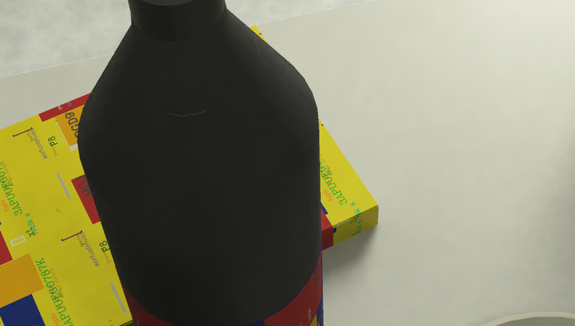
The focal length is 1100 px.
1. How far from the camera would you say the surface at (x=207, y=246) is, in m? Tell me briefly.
Maybe 0.384 m.
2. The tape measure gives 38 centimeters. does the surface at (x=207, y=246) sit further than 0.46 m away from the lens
Nope
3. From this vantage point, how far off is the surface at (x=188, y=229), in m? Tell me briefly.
Depth: 0.371 m.
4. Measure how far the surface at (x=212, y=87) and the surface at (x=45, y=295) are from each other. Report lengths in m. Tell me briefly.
0.287 m
